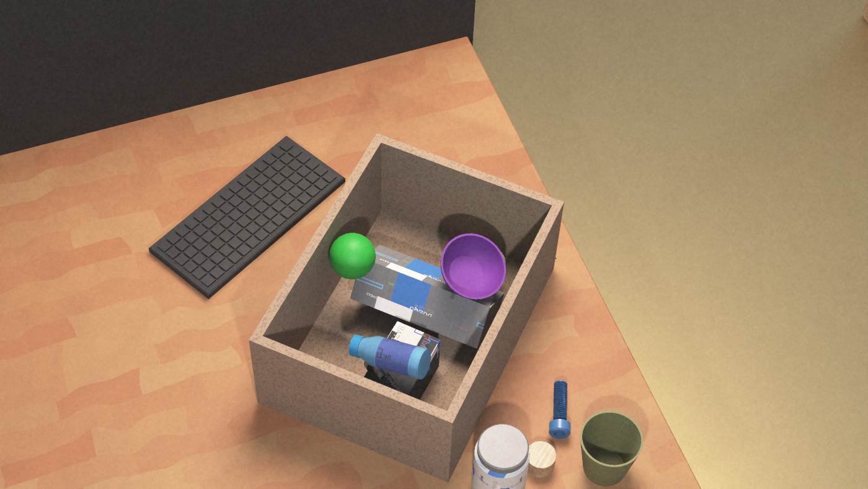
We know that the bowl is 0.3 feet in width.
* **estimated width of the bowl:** 0.3 feet
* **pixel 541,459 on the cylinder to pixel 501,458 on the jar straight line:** 0.4 feet
